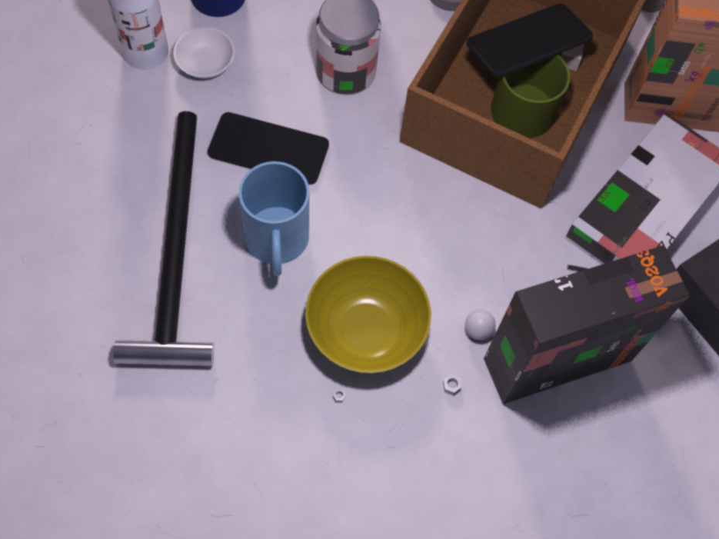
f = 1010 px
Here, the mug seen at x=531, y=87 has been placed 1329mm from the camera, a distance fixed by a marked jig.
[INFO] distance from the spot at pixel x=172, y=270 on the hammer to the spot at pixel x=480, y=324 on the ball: 363mm
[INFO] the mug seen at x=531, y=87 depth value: 1329mm
